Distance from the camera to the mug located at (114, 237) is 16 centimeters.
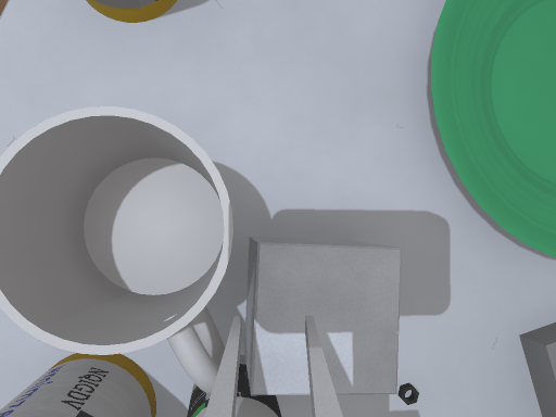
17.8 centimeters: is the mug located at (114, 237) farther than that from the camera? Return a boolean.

False

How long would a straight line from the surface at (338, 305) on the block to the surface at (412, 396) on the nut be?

I get 8 centimeters.

